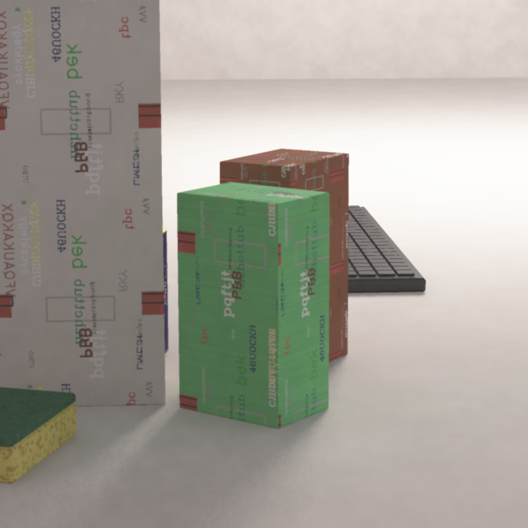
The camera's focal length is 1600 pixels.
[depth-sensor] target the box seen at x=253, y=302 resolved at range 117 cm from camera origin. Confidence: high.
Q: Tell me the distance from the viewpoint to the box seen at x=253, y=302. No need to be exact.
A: 117 cm.
